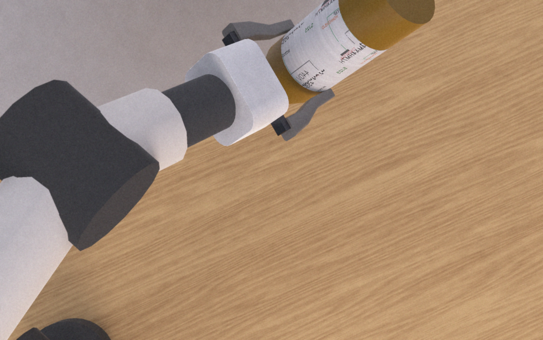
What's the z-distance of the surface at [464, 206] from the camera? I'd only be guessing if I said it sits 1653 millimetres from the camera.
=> ~719 millimetres
